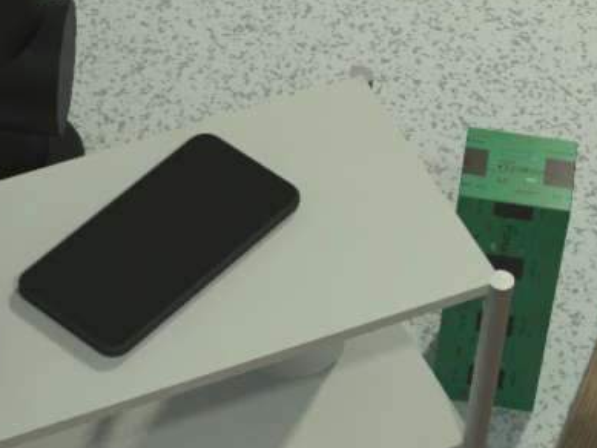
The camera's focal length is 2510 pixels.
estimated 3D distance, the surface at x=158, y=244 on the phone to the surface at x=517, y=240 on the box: 0.43 meters
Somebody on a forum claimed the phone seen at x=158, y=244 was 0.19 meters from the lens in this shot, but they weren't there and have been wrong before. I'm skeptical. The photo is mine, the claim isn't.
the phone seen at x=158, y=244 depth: 1.38 meters
